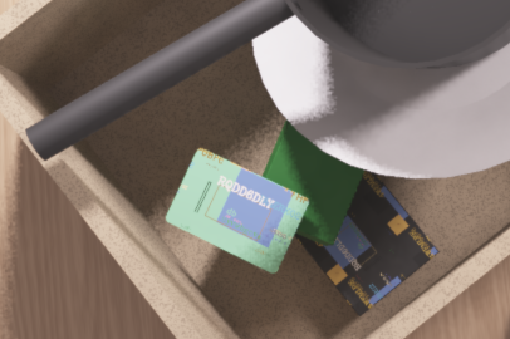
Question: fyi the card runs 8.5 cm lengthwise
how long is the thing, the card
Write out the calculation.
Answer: True span ≈ 8.5 cm (as stated)
So the length is 8.5 cm.
